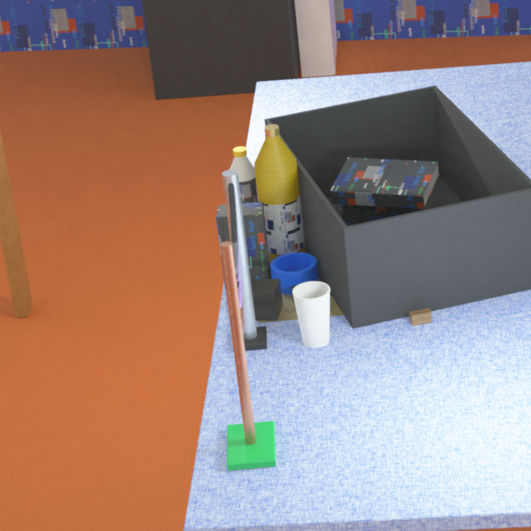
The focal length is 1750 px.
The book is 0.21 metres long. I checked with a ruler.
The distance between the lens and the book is 3.7 metres.
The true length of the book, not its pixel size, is 0.21 metres.
